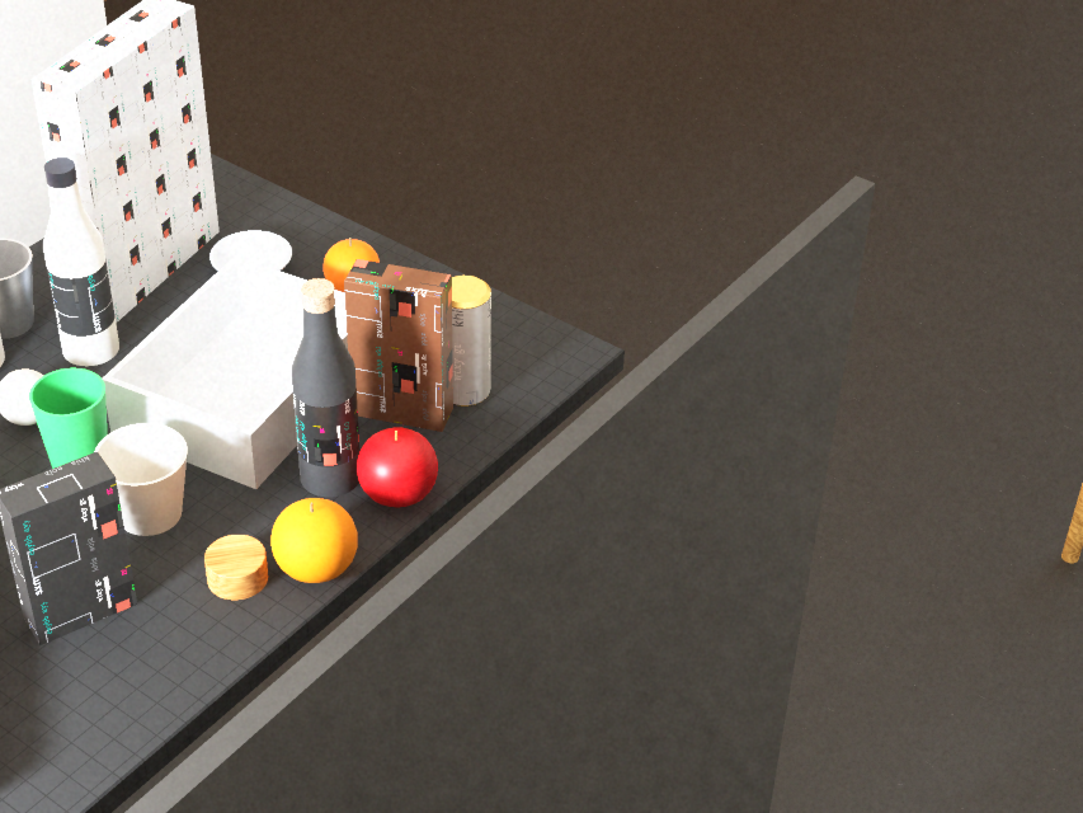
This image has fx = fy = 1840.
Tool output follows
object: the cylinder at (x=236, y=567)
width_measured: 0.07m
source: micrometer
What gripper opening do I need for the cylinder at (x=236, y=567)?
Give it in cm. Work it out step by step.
Physical size ≈ 7.0 cm (as stated)
There's nothing to calculate: the width is 7.0 cm.
